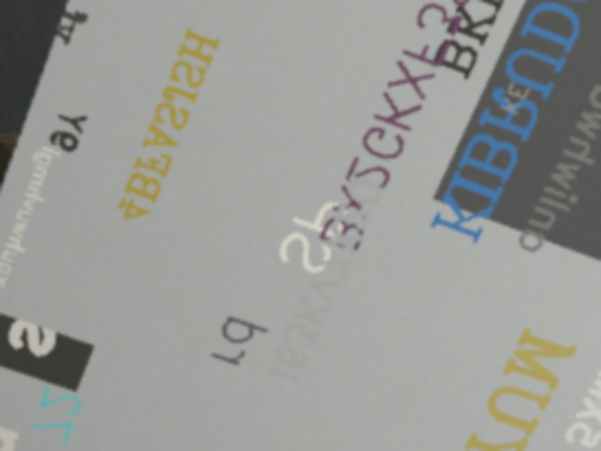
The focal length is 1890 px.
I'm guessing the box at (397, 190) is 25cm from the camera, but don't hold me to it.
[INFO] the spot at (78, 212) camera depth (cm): 40.1
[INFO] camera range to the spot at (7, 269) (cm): 40.7
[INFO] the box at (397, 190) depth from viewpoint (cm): 40
